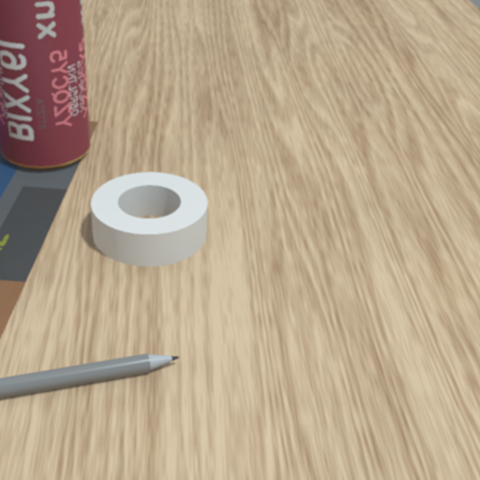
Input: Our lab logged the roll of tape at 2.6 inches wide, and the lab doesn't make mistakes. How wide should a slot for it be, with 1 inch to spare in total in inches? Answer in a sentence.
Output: That would be 3.6 inches.
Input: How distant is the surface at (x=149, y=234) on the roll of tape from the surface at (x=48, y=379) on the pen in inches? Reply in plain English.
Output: Straight-line distance, the surface at (x=48, y=379) on the pen to the surface at (x=149, y=234) on the roll of tape: 4.2 inches.
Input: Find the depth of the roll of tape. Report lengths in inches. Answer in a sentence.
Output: The scene depth at the roll of tape is 17 inches.
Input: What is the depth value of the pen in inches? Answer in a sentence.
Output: In camera coordinates, the pen has a depth of 14 inches.
